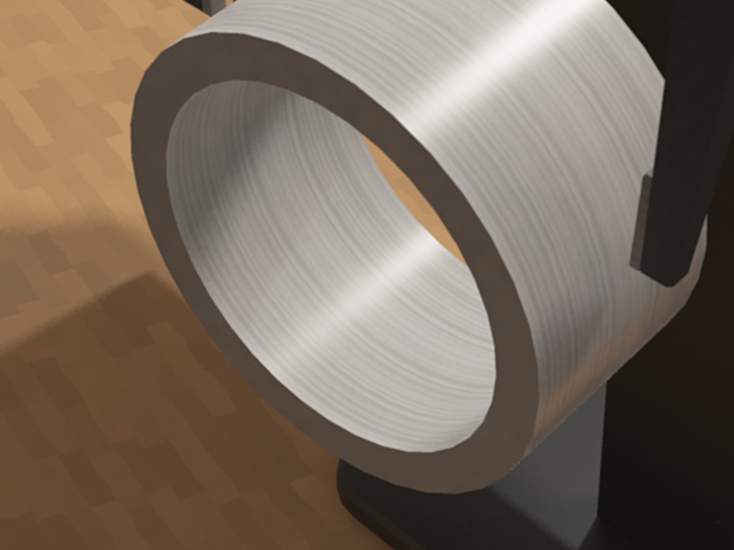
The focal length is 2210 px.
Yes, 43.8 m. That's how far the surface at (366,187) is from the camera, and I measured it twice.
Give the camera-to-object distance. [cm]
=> That 43.8 m doesn't fit this picture. I'd estimate 43.8cm.
